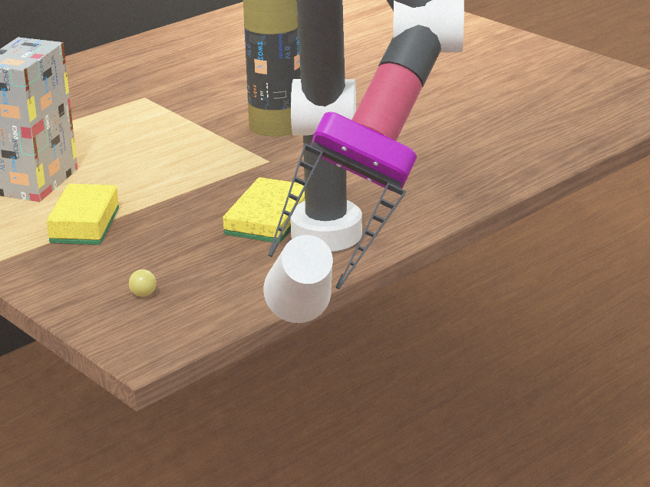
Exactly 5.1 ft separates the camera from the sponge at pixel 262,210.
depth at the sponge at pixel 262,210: 5.1 ft.
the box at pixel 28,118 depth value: 5.2 ft.
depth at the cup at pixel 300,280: 3.9 ft.
